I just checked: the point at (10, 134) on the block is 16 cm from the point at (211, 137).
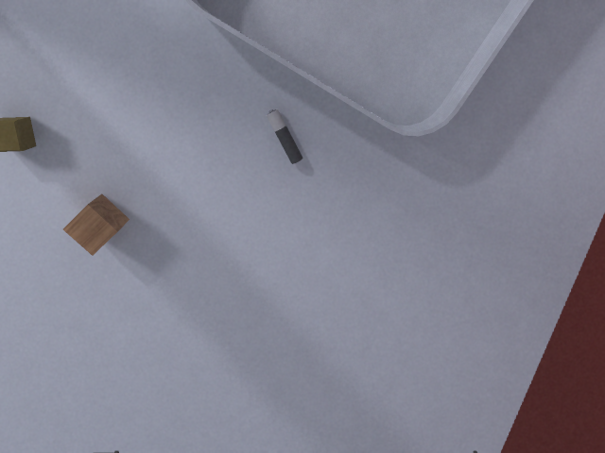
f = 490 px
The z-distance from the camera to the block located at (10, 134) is 39 cm.
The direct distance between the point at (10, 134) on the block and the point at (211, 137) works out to 16 cm.
